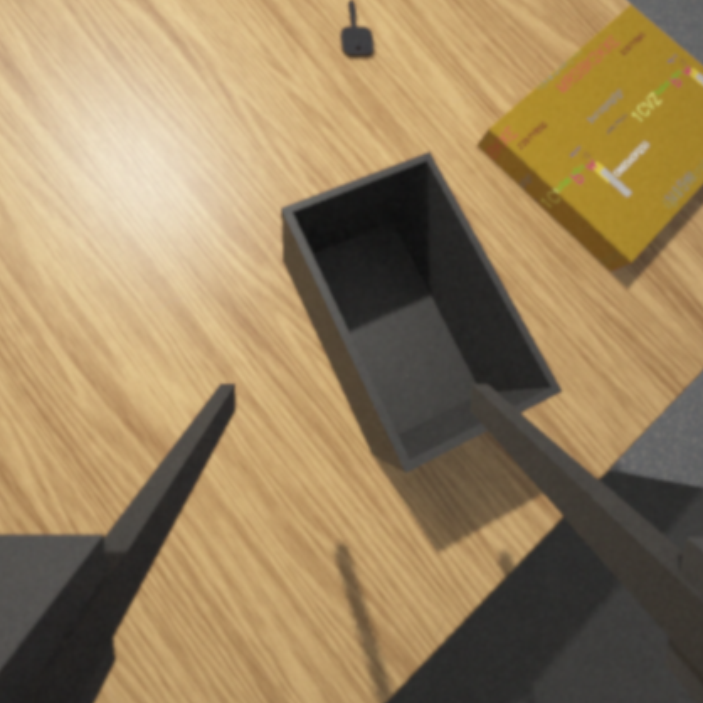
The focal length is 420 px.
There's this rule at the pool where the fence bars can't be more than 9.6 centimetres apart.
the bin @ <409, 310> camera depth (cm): 27.4
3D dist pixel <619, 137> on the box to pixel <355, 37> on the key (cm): 20.4
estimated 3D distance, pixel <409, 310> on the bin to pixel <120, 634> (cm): 24.6
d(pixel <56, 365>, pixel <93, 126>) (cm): 16.4
